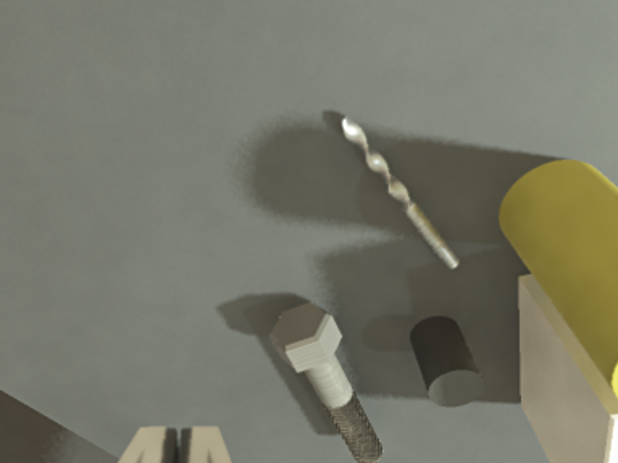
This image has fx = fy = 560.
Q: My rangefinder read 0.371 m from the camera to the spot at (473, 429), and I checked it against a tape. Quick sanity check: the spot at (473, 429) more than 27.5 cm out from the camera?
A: Yes
